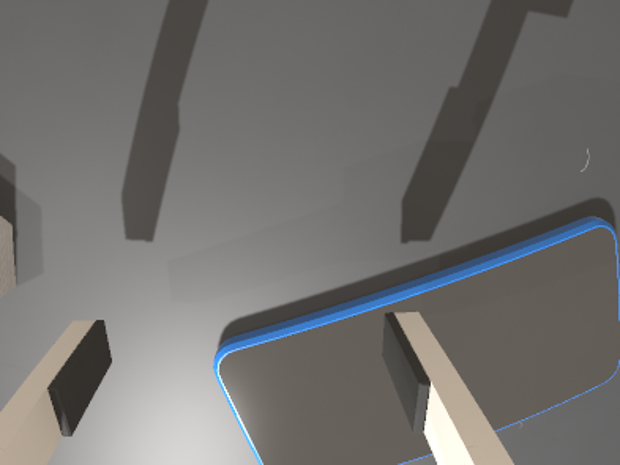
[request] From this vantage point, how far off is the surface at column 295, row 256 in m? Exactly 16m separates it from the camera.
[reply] It looks closer to 0.146m, so I'd double-check that 16m.
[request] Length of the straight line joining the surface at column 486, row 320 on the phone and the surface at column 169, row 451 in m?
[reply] roughly 0.125m
